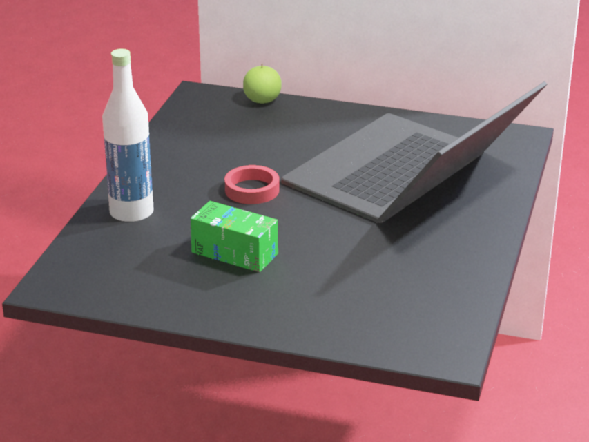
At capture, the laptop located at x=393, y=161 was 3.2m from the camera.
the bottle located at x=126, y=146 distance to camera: 2.9m
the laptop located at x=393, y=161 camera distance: 3.2m
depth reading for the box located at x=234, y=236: 2.8m
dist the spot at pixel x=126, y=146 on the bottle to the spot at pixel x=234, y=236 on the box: 0.3m
